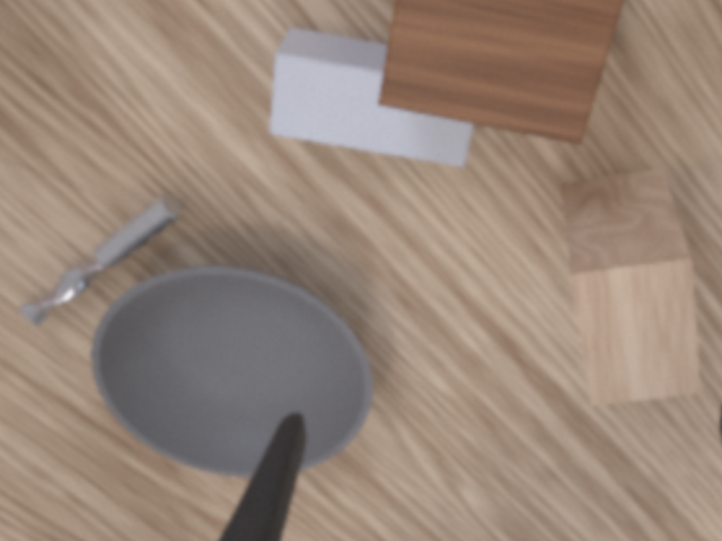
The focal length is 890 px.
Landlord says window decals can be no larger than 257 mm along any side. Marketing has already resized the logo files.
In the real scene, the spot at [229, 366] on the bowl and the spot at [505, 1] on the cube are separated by 215 mm, point to point.
